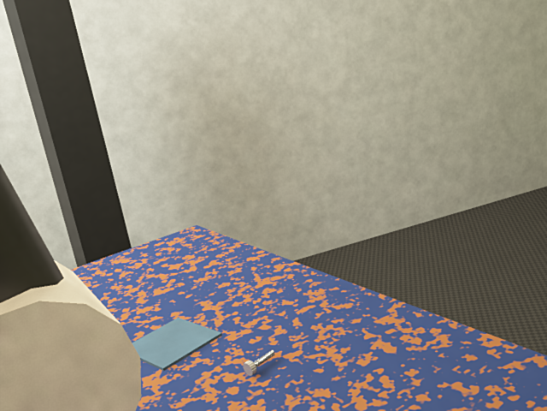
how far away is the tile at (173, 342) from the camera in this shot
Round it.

60 cm

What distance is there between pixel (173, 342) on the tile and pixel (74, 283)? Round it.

28 cm

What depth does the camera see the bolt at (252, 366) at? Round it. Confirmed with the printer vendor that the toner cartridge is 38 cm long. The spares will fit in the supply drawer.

52 cm

